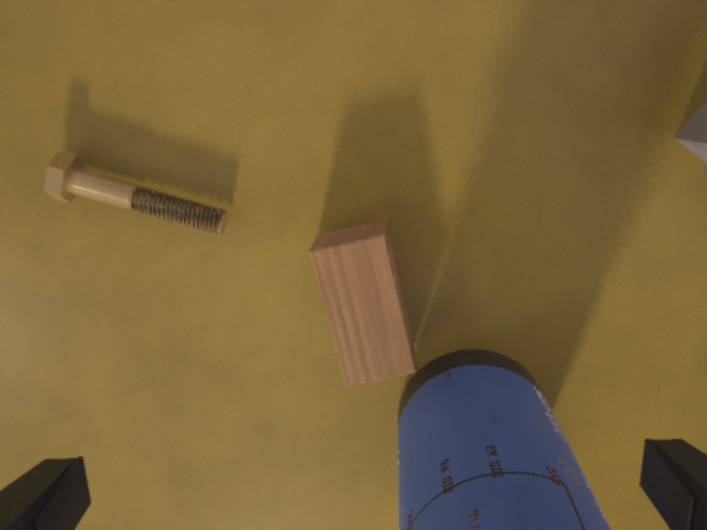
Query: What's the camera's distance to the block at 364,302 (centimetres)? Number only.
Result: 21.6
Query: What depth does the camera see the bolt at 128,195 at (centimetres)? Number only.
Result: 22.5
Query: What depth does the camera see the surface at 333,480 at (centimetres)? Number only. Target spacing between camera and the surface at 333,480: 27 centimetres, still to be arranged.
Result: 26.6
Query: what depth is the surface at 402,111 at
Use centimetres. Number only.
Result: 22.3
